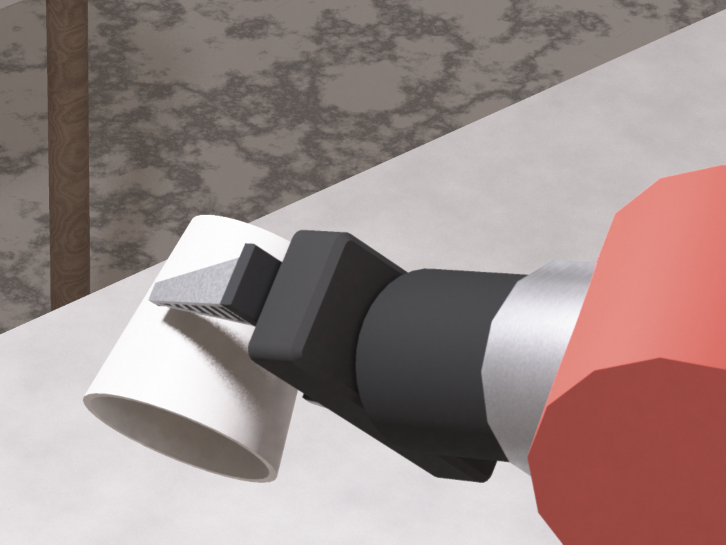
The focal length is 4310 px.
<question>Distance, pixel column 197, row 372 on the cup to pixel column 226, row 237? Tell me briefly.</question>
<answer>Just about 0.06 m.</answer>
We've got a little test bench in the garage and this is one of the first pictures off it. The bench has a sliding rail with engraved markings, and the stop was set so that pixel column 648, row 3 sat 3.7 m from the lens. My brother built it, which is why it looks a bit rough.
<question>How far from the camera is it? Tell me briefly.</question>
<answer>The depth is 3.7 m.</answer>
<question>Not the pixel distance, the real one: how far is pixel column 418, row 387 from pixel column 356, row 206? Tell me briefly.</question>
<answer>I get 0.79 m.</answer>
